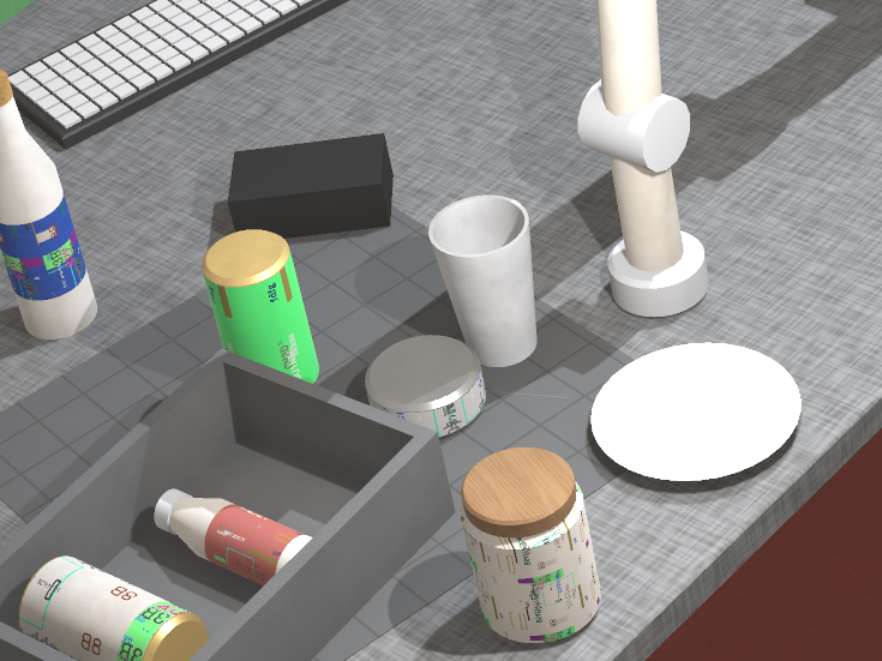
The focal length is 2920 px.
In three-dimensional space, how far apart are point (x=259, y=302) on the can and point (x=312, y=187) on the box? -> Approx. 0.22 metres.
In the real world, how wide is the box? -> Approx. 0.08 metres.
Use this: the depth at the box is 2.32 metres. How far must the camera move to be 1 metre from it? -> 1.32 metres.
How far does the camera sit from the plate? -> Approx. 2.06 metres.
